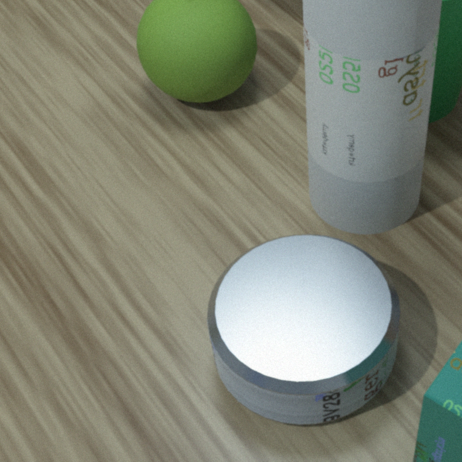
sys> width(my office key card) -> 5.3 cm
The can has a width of 8.2 cm.
